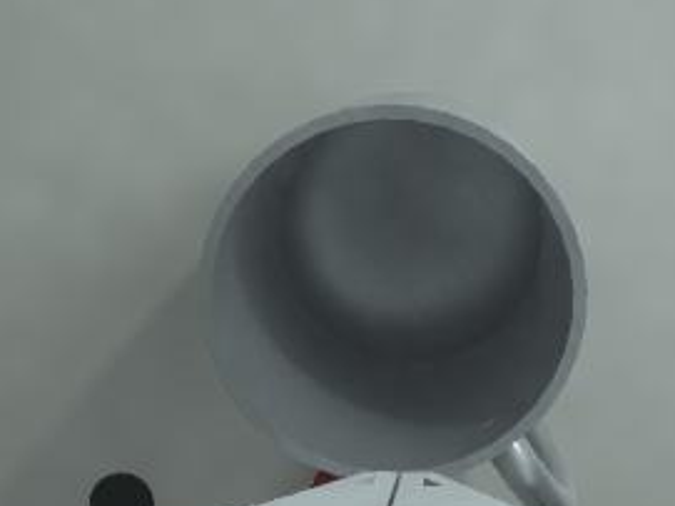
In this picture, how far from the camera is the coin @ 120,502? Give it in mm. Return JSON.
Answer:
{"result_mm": 338}
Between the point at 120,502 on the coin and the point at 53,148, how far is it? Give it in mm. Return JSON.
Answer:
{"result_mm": 112}
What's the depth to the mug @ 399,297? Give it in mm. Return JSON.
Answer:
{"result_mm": 313}
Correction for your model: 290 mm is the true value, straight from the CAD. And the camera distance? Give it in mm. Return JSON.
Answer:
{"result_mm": 290}
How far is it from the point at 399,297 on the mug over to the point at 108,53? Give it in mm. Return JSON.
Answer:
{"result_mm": 103}
